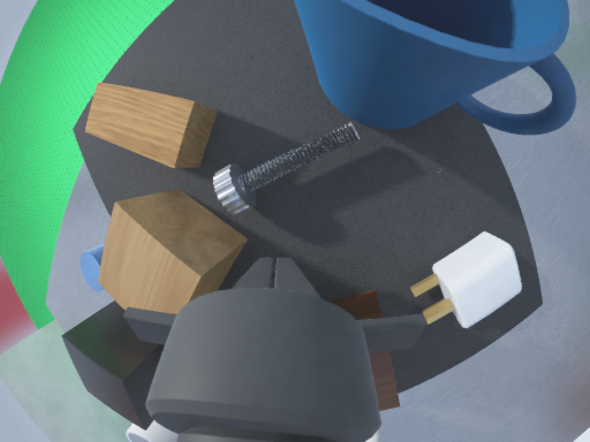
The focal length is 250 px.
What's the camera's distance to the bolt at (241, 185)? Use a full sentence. The camera sees the bolt at (241, 185) at a depth of 139 millimeters.
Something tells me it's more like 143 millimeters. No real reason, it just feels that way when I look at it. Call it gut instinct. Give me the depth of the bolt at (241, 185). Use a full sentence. Measured from the camera, the bolt at (241, 185) is 139 millimeters away.
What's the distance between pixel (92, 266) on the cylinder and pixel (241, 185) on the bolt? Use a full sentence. Going straight from pixel (92, 266) on the cylinder to pixel (241, 185) on the bolt covers 169 millimeters.
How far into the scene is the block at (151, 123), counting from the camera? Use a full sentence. The distance between the lens and the block at (151, 123) is 131 millimeters.
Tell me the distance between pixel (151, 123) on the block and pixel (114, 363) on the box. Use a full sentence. The vector from pixel (151, 123) on the block to pixel (114, 363) on the box has a length of 144 millimeters.
